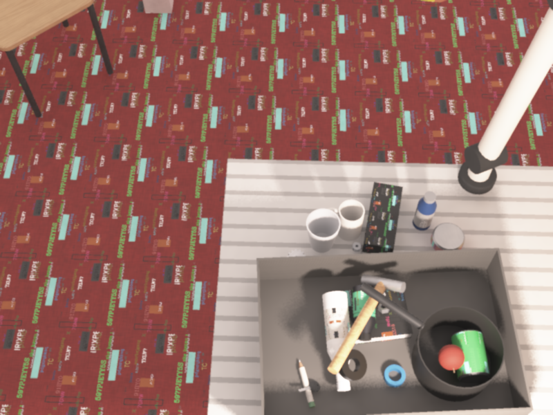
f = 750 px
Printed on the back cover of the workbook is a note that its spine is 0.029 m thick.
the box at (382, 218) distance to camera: 2 m
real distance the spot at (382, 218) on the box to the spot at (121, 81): 1.9 m
